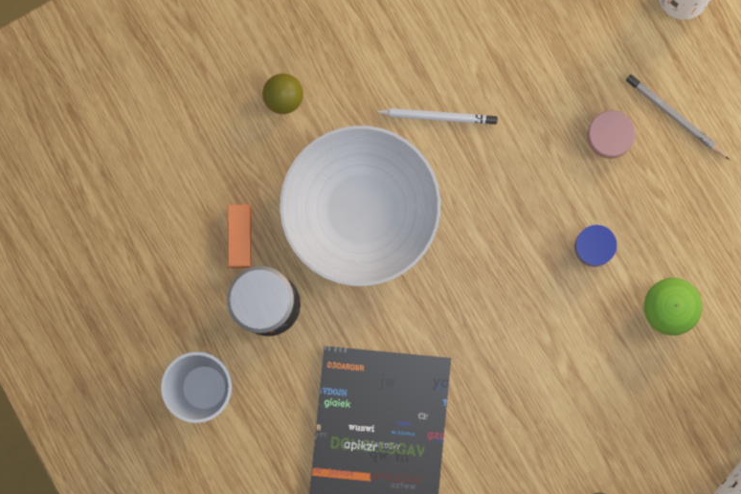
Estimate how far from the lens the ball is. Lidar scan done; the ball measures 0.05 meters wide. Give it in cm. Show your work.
True span = 5.0 cm (your figure)
Edges: (262, 93), (303, 93)
Span in pixels = 303 - 262 = 41 px
Focal length ≈ 2050 px
Depth = focal length × true span / span in pixels = 2050 × 5.0 / 41 = 250.0 cm
